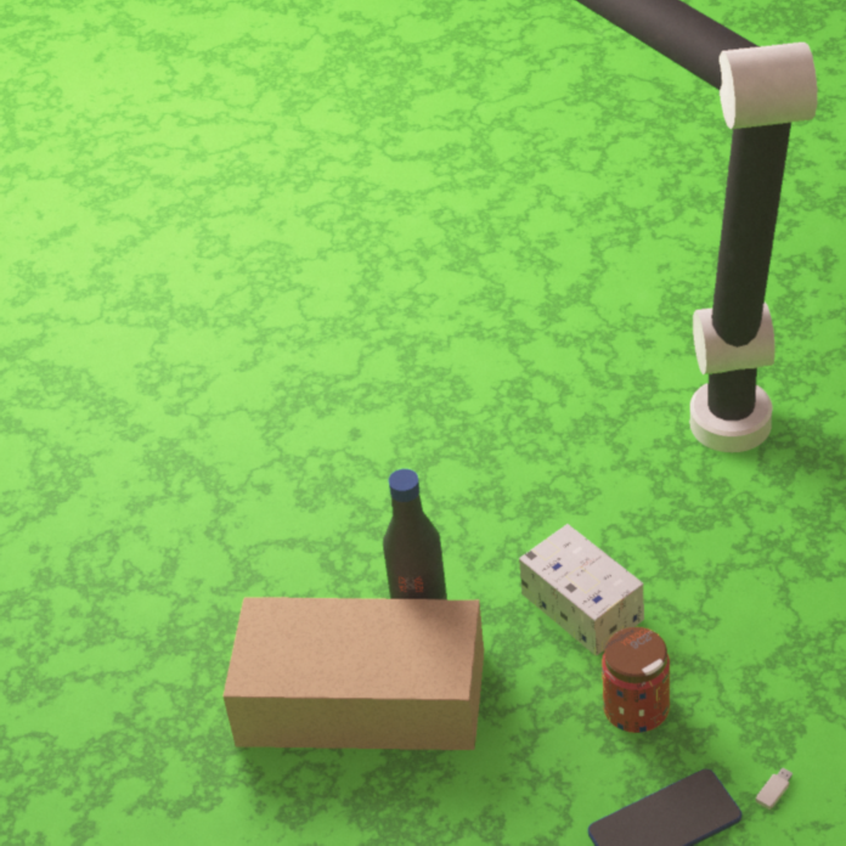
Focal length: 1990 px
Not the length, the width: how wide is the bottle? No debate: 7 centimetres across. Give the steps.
Physical size ≈ 7.0 cm, as given
There's nothing to calculate: the width is 7.0 cm.
